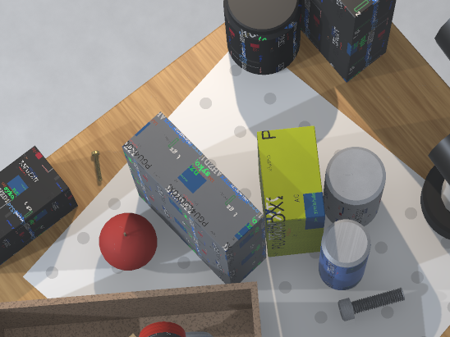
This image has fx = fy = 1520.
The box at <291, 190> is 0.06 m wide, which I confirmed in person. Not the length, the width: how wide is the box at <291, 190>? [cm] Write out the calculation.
Physical span = 6.0 cm (as stated)
No estimate is needed, so the answer is 6.0 cm.
